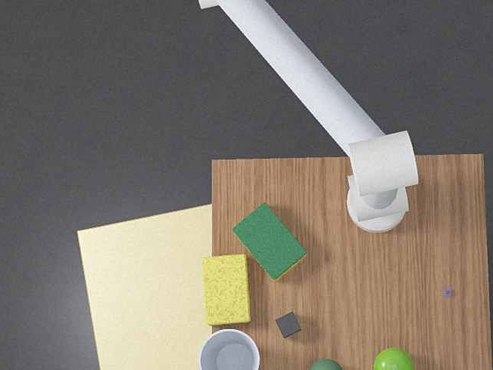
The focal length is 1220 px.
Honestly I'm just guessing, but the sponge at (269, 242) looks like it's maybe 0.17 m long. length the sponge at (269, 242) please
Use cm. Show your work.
Distance from the camera ≈ 189.5 cm
Endpoints: (248, 216), (291, 268)
Size in pixels = √((291 - 248)² + (268 - 216)²) = 67 px
Physical size = distance from the camera · size in pixels / focal length = 189.5 · 67 / 1220 = 10.4 cm
